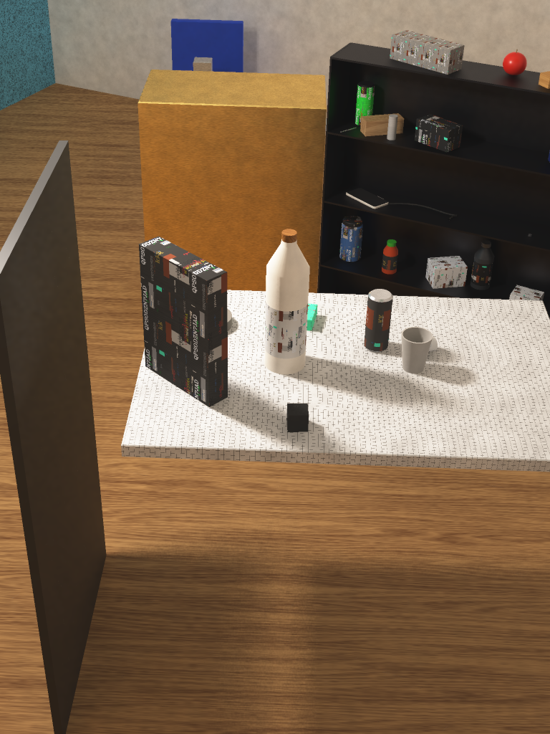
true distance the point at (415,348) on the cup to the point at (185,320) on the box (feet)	1.6
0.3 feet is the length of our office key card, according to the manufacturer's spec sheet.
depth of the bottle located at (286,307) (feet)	6.9
